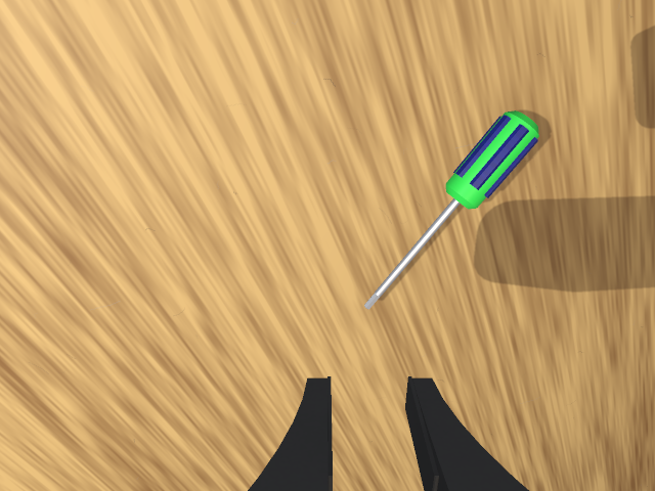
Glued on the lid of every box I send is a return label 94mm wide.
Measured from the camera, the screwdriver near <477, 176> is 206mm away.
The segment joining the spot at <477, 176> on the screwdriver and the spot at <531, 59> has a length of 62mm.
